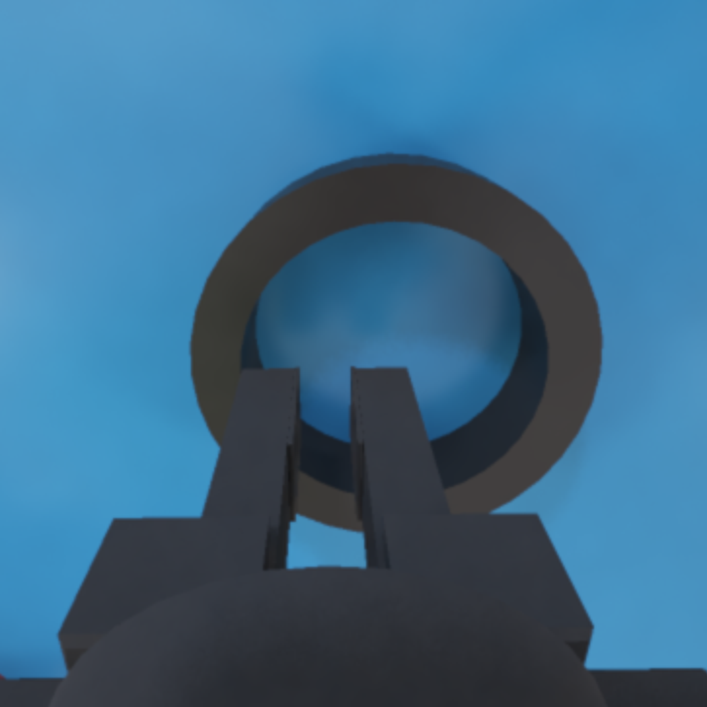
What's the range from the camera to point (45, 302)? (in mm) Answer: 158 mm.
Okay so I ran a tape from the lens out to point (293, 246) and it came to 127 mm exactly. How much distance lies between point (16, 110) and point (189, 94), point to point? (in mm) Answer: 45 mm.
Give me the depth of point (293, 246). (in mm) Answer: 127 mm.
